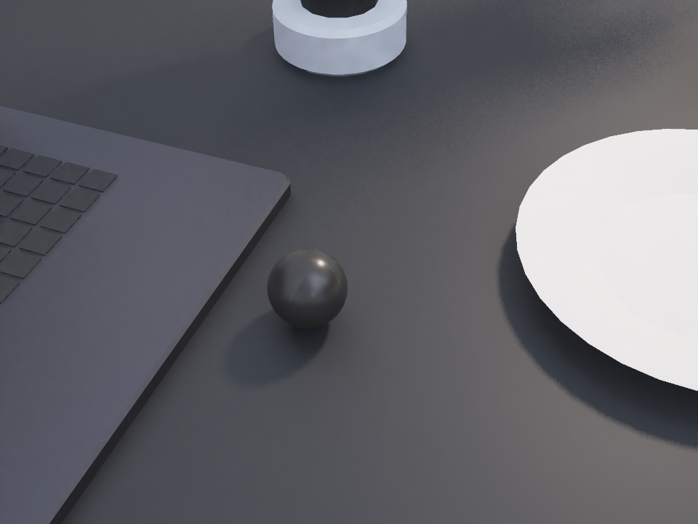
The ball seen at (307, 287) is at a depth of 48.7 centimeters.
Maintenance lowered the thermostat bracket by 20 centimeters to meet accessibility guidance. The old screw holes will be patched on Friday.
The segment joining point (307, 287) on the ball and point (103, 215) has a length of 14.4 centimeters.
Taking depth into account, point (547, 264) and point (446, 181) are 9.9 centimeters apart.
